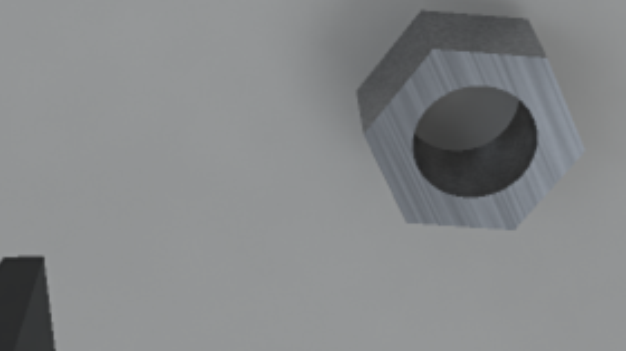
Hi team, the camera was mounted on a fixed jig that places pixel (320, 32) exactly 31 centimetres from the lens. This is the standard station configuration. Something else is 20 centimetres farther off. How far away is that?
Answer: 51 centimetres
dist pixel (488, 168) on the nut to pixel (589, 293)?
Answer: 5.3 centimetres
